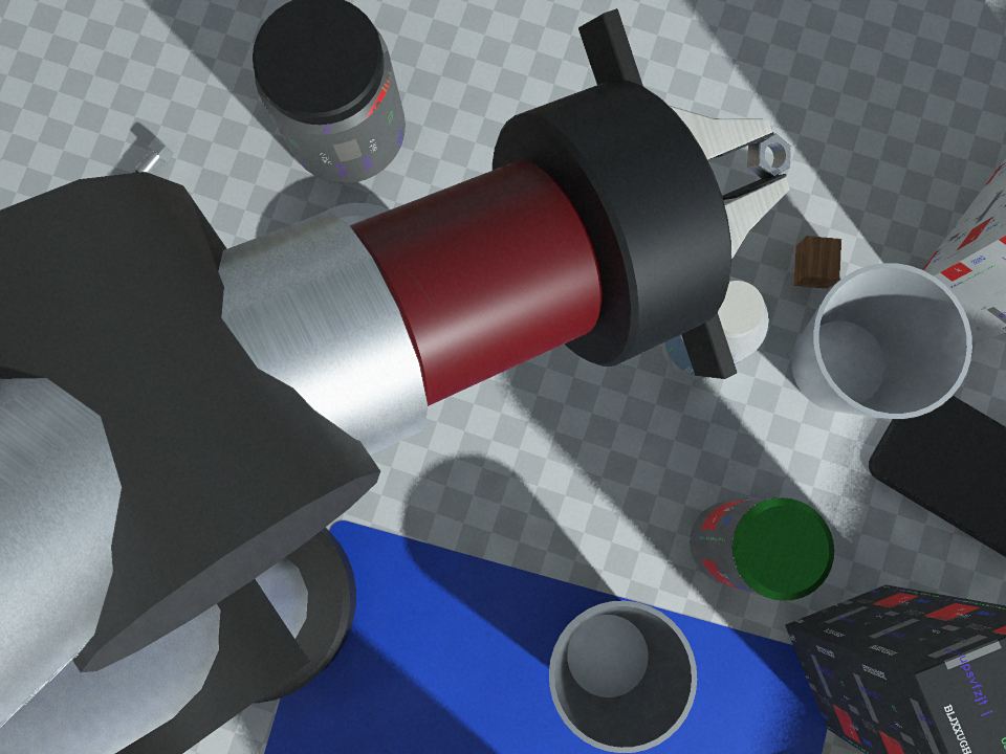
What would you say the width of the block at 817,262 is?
Somewhere near 27 millimetres.
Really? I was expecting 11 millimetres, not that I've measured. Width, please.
Just about 27 millimetres.
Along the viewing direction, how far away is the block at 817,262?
Depth: 663 millimetres.
